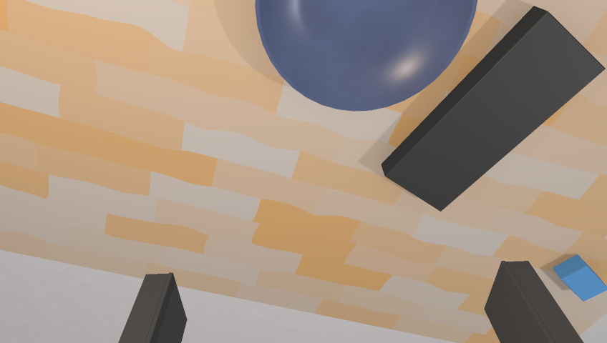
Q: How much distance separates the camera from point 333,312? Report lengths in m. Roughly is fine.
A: Around 0.52 metres.
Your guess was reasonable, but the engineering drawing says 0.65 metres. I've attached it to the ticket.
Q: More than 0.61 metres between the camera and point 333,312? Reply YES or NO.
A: YES.
